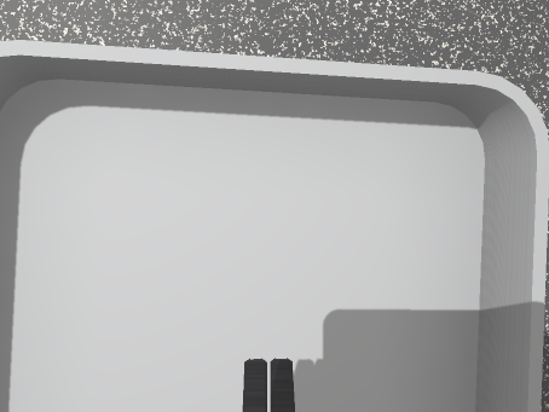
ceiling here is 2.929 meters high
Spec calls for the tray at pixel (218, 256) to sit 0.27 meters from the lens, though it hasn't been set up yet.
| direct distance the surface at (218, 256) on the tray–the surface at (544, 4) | 0.16 meters. |
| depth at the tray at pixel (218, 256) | 0.168 meters. |
